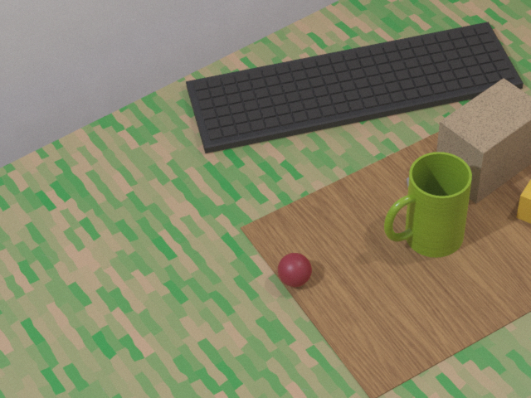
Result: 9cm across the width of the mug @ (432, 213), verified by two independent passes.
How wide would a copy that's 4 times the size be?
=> 36cm.
